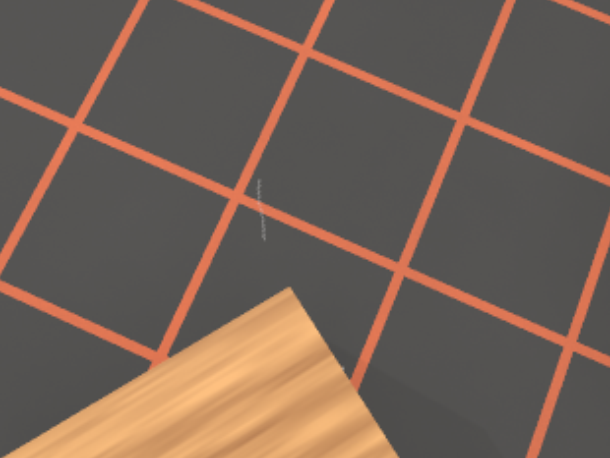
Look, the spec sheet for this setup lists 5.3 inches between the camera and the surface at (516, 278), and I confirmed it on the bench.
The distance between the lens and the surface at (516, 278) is 5.3 inches.
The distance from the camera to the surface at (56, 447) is 3.5 inches.
